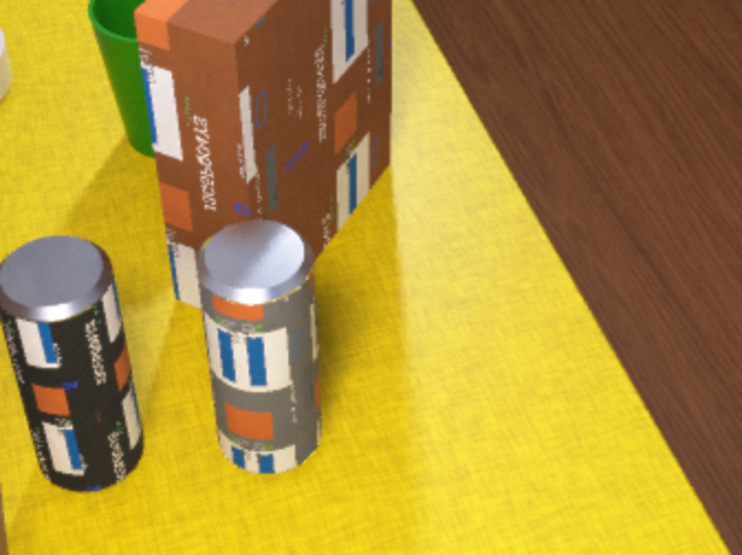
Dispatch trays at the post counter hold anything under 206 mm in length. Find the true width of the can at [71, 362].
around 50 mm
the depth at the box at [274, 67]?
around 702 mm
